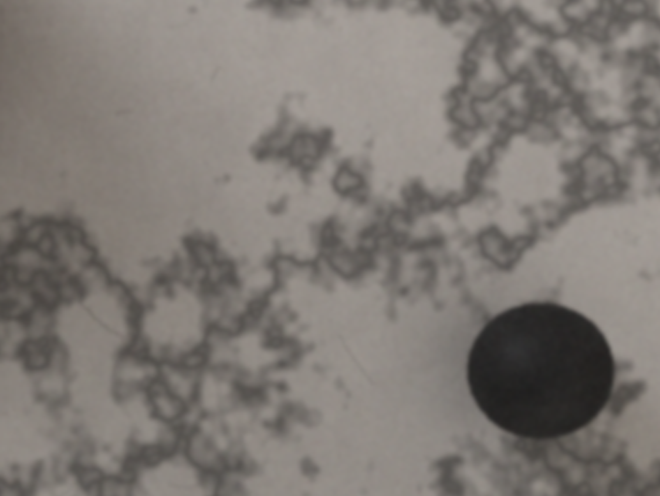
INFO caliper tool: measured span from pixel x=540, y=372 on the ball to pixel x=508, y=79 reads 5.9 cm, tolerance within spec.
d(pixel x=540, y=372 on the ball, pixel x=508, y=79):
5.9 cm.
